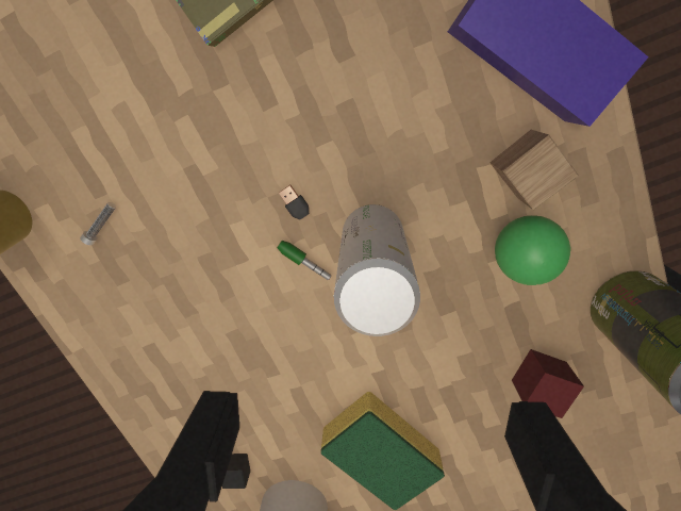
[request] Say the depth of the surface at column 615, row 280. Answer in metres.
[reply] 0.394m.
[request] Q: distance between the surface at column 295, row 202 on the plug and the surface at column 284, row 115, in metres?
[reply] 0.071m.
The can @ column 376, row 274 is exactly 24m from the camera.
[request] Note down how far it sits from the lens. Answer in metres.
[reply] That 24m doesn't fit this picture. I'd estimate 0.269m.
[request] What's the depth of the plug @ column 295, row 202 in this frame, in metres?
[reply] 0.384m.
